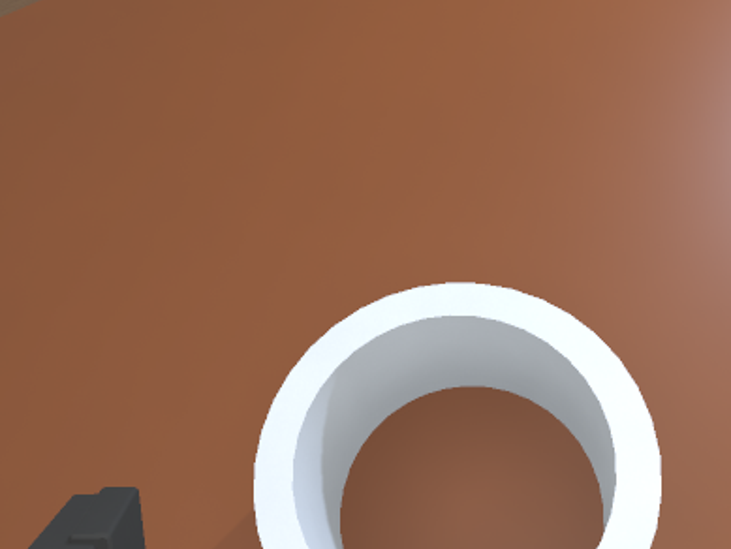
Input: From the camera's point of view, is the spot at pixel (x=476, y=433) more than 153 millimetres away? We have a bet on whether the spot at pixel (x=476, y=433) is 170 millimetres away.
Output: Yes.
